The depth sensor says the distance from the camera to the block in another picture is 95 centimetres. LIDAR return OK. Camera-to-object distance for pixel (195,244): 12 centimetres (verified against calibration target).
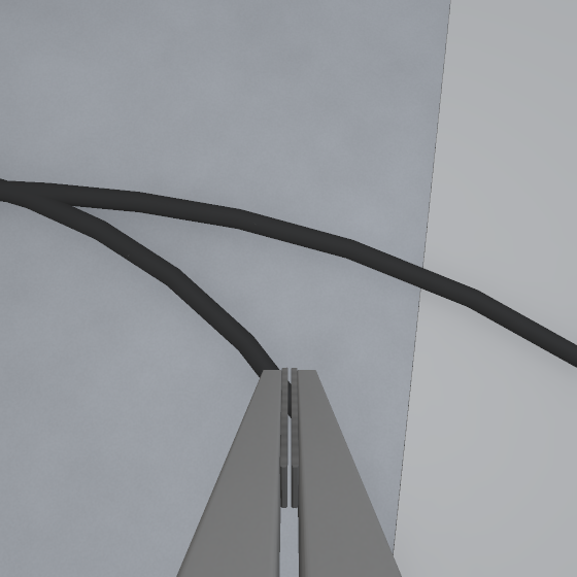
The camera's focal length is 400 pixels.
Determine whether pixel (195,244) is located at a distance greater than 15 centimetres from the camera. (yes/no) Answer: No.
